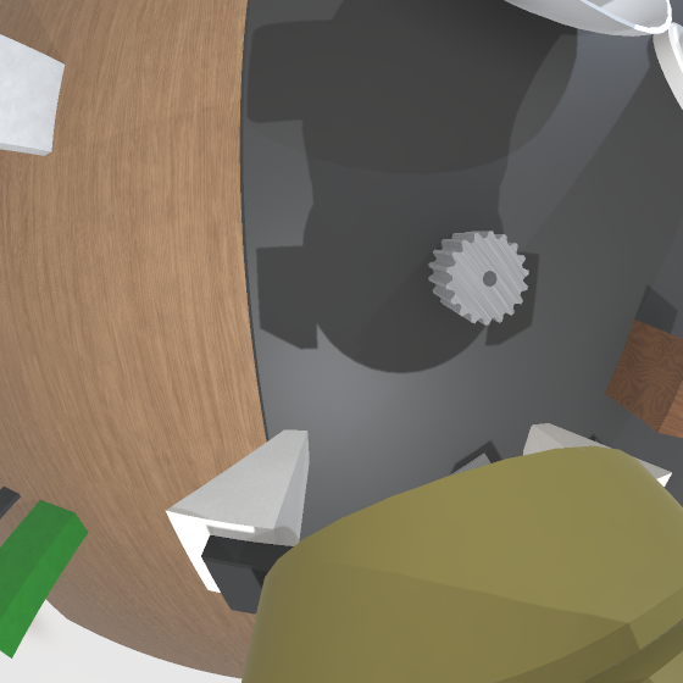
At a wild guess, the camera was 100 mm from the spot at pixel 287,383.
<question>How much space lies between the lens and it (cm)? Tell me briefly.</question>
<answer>That's 13.9cm.</answer>
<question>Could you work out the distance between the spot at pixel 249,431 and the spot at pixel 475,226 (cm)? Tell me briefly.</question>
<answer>Around 100.2cm.</answer>
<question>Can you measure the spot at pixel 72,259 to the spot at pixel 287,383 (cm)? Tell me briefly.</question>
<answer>About 115.1cm.</answer>
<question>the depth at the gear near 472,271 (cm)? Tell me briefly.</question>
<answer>About 10.3cm from the camera.</answer>
